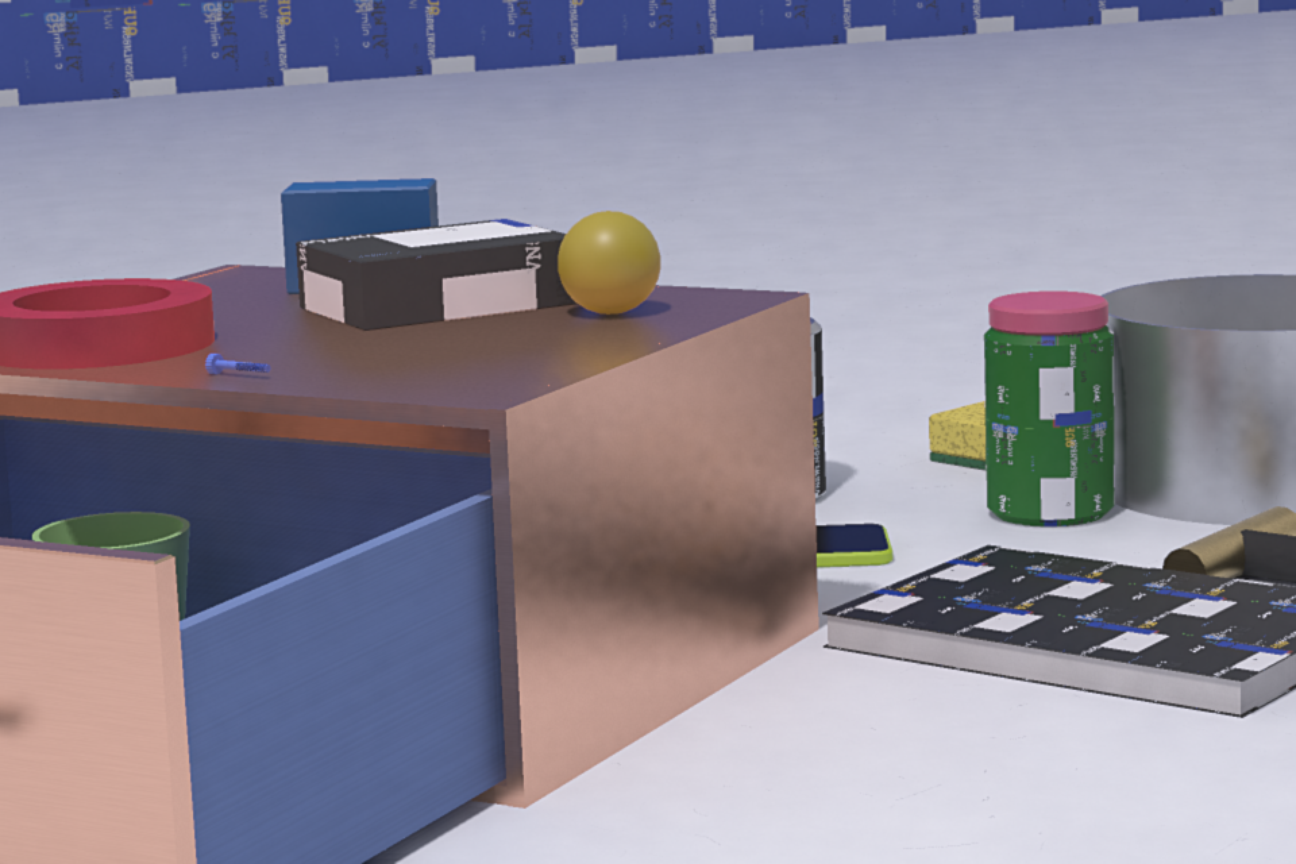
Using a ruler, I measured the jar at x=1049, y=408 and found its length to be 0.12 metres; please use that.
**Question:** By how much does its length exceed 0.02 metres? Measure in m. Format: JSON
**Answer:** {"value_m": 0.1}

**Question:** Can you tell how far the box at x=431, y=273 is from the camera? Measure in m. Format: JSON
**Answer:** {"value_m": 1.36}

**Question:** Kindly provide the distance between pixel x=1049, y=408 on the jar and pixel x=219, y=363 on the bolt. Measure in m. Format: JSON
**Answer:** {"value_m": 0.5}

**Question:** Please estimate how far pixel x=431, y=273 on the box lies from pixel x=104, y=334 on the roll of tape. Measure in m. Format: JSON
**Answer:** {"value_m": 0.15}

